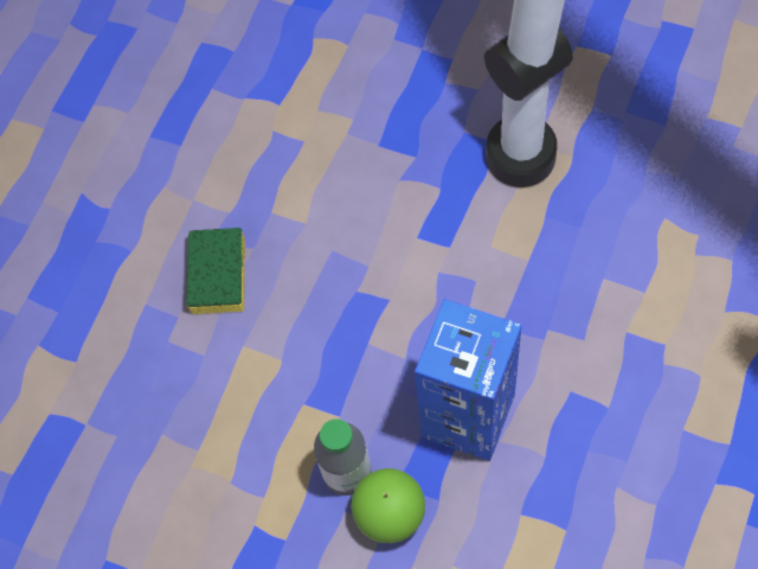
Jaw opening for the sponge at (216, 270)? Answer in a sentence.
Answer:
I'd estimate 62mm.
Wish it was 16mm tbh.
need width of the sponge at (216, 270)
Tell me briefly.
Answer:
62mm
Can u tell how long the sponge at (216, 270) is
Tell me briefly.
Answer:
About 93mm, I think.
